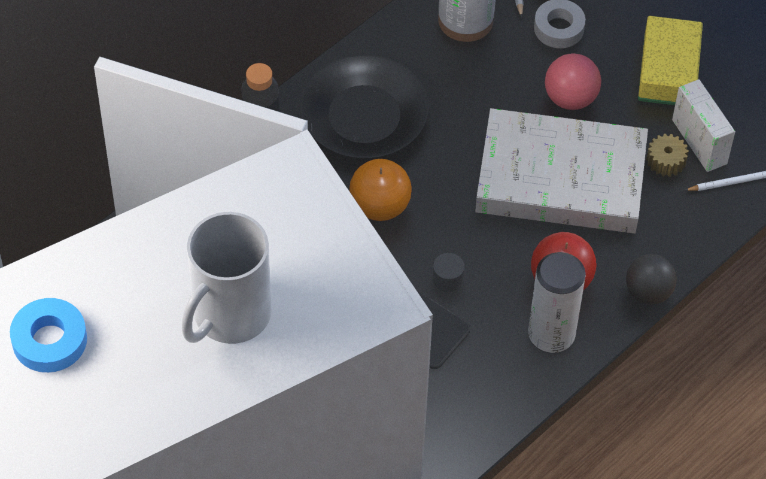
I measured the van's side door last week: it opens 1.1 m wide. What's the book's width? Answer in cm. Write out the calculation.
Depth ~ 267.0 cm
Endpoints: (482, 160), (642, 181)
Apparent span = sqrt((642 - 482)**2 + (181 - 160)**2) = 161 px
Focal length ~ 2300 px
Real span = depth * apparent span / focal length = 267.0 * 161 / 2300 = 18.7 cm
